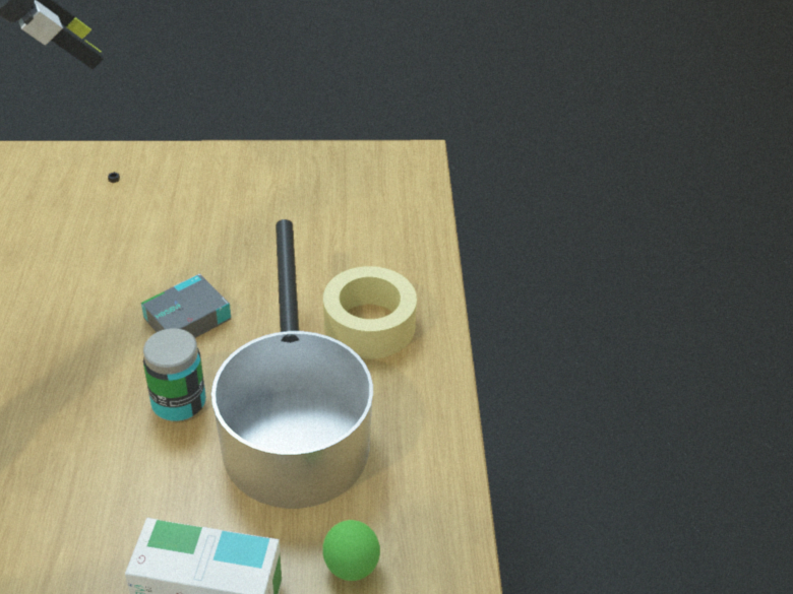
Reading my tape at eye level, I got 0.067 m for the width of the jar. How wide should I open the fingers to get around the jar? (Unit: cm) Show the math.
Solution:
True span ≈ 6.7 cm (your figure)
Answer: 6.7 cm
